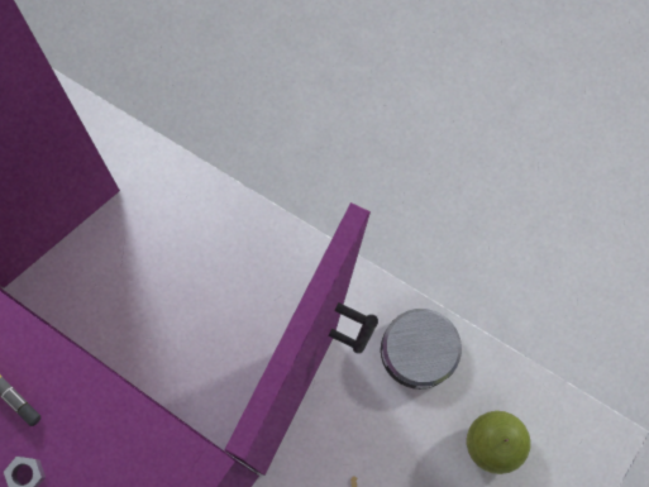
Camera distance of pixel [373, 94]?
About 207 cm

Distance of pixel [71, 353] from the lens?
About 53.2 cm

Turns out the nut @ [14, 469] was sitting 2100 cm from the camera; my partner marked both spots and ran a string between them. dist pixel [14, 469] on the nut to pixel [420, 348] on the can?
About 53.9 cm

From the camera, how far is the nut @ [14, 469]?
About 50.6 cm, going by the photo. Is 2100 cm a typo?

